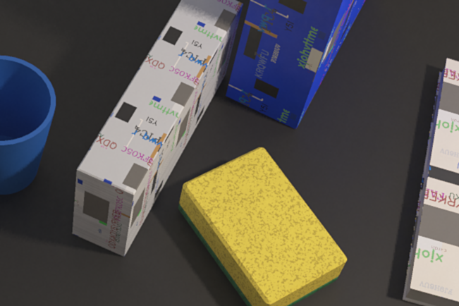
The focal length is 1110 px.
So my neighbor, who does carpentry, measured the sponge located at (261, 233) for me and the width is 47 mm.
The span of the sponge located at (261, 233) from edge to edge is 47 mm.
